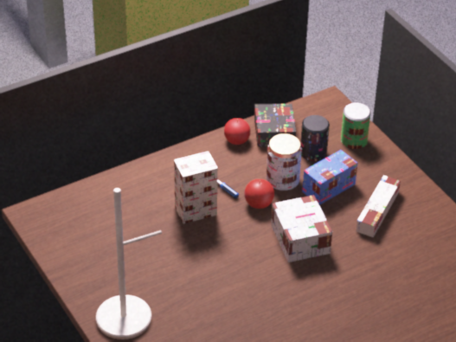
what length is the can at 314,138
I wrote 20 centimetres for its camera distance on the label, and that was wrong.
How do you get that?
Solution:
Distance ≈ 357.1 cm
Endpoints: (312, 161), (316, 115)
Apparent size = sqrt((316 - 312)^2 + (161 - 115)^2) = 46 px
Focal length ≈ 1330 px
Physical size = distance * apparent size / focal length = 357.1 * 46 / 1330 = 12.4 cm
